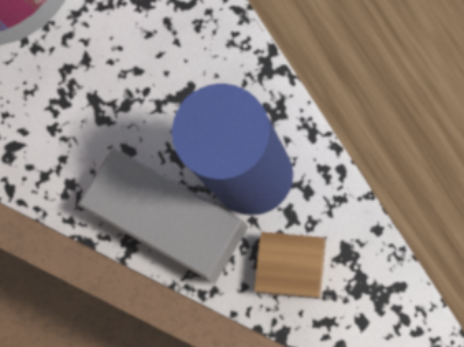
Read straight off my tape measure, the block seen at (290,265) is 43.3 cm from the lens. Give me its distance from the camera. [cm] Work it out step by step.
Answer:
Distance from the camera = 43.3 cm (from the question)
No estimate is needed, so the answer is 43.3 cm.
